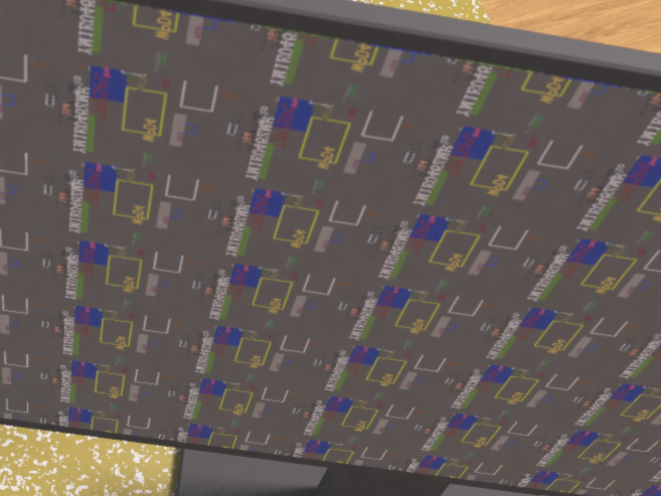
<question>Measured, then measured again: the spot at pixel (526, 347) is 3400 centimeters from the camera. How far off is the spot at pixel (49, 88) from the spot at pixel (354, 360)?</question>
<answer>About 21.5 centimeters apart.</answer>
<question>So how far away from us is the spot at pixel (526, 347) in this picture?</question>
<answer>I think there's been a mix-up: it looks like 59.5 centimeters, not 3400 centimeters.</answer>
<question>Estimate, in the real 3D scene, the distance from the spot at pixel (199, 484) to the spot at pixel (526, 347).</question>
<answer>Looks like 32.3 centimeters.</answer>
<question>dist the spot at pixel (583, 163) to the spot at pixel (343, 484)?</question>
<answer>Close to 36.3 centimeters.</answer>
